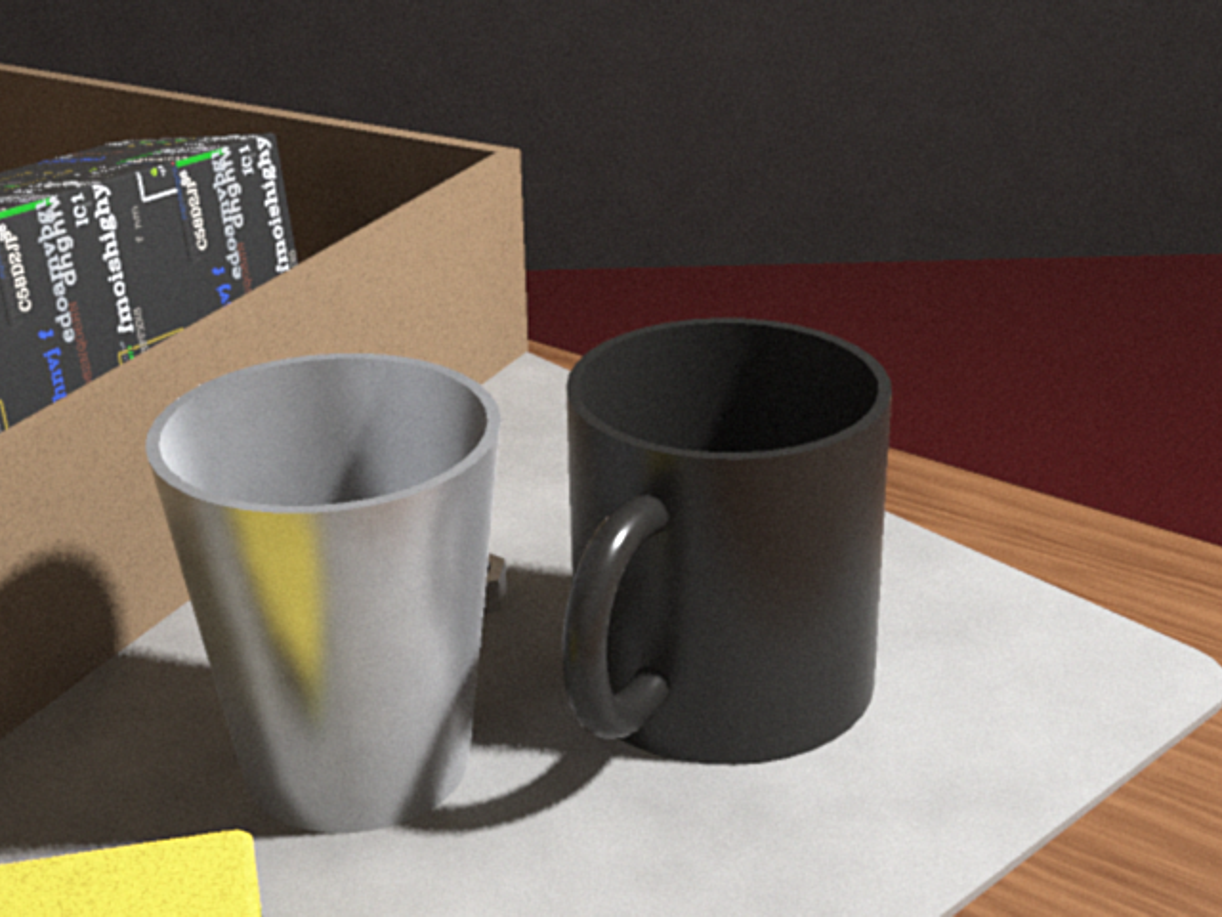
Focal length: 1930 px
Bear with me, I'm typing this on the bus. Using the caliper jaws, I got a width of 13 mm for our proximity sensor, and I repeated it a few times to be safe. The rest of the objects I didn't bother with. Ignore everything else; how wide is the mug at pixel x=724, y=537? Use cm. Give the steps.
Depth ≈ 46.9 cm
Endpoints: (571, 540), (880, 544)
Size in the image = √((880 - 571)² + (544 - 540)²) = 309 px
Physical size = depth · size in the image / focal length = 46.9 · 309 / 1930 = 7.5 cm
